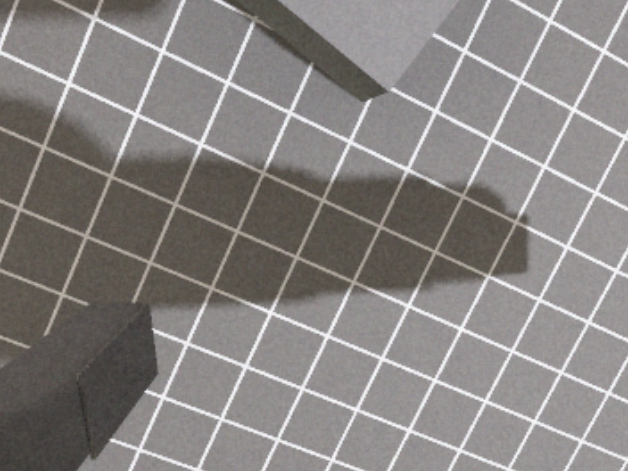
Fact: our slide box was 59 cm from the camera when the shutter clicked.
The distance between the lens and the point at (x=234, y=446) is 15 cm.
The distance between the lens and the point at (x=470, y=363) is 14.6 cm.
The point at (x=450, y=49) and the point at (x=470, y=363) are 7.4 cm apart.
